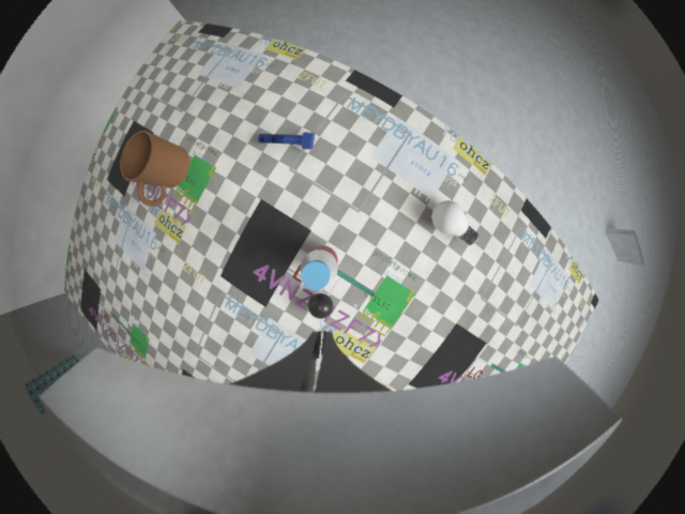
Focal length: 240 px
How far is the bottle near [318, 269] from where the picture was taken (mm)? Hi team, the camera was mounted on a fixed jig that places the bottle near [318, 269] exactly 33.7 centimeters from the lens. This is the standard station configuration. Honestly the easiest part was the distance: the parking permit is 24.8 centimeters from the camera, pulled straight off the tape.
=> That's 337mm.
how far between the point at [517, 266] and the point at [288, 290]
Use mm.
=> 574mm
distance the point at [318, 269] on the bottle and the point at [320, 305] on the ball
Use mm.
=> I get 149mm.
